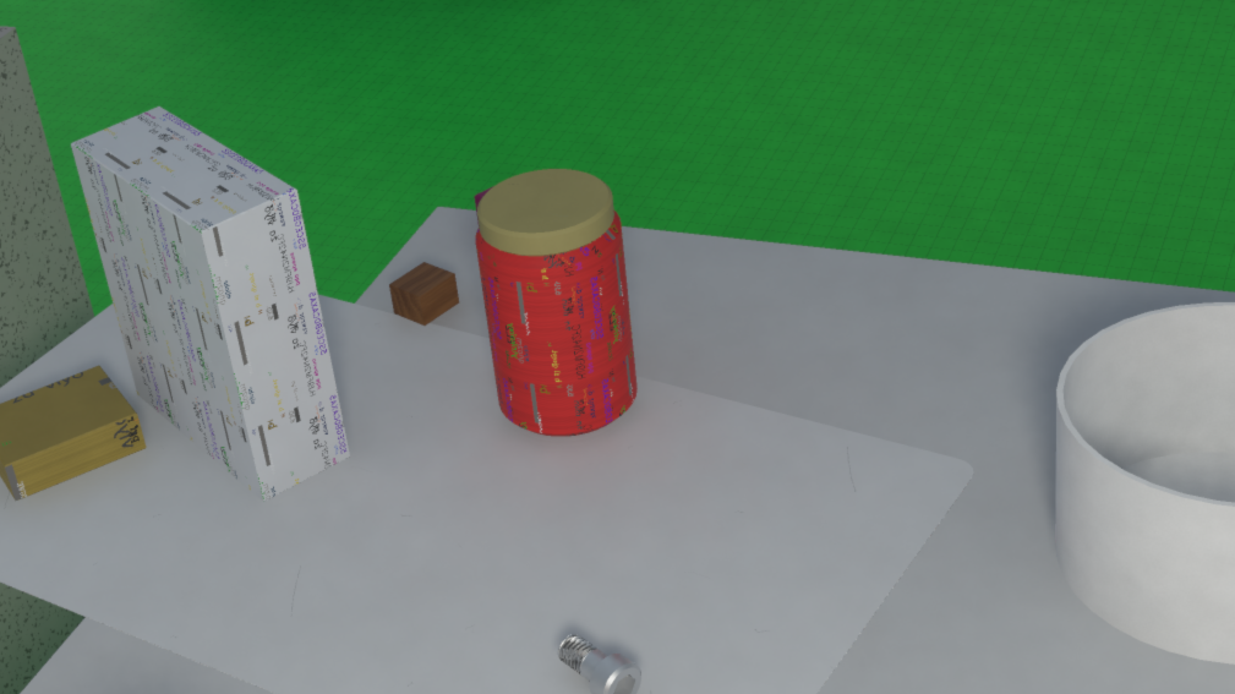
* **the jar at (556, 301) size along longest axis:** 15.3 cm
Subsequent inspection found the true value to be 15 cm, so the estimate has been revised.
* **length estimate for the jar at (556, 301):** 15 cm
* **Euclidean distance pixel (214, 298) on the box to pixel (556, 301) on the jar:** 18.6 cm
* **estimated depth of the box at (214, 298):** 106.1 cm
